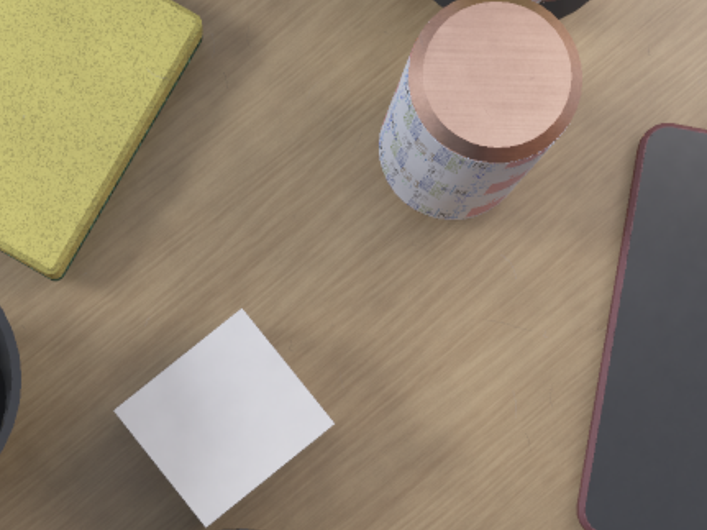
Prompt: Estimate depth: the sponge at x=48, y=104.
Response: 0.727m.

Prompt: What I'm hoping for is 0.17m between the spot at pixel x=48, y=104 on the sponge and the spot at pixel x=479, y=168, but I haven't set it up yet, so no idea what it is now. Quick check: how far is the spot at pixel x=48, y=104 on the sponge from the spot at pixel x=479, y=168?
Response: 0.174m.

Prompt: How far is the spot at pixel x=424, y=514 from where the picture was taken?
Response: 0.743m.

